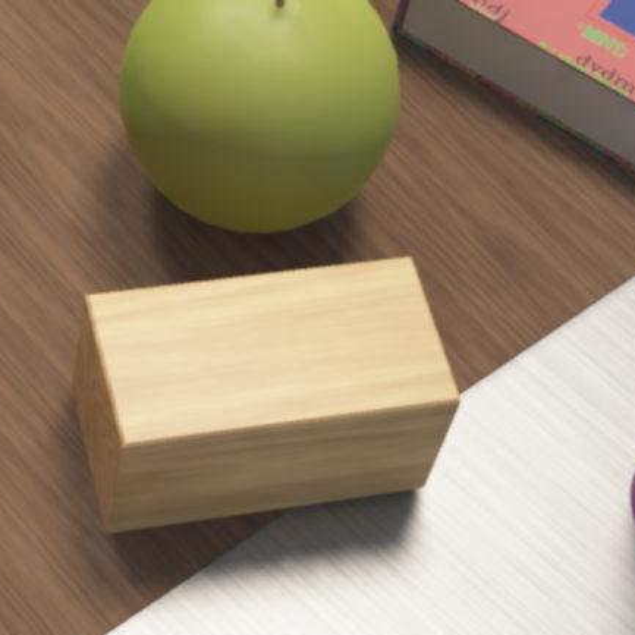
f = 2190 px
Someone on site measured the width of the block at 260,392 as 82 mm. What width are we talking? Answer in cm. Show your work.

Actual size ~ 8.2 cm, as given
So the width is 8.2 cm.
